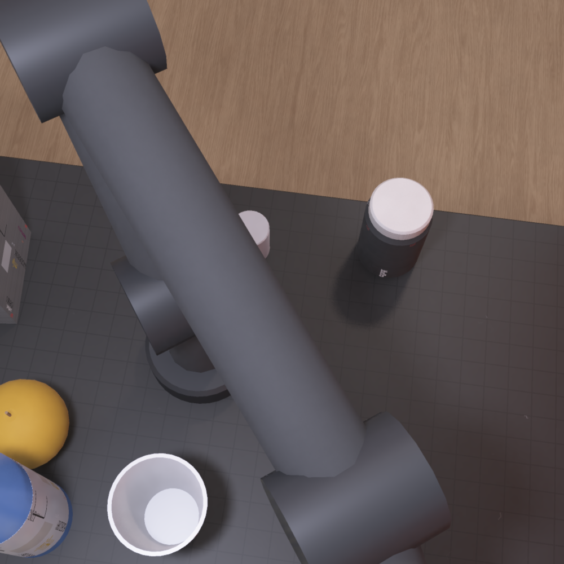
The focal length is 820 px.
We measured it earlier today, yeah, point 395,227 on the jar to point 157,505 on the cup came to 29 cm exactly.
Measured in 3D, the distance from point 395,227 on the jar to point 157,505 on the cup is 29 cm.
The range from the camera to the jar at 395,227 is 64 cm.
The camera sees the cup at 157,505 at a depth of 65 cm.
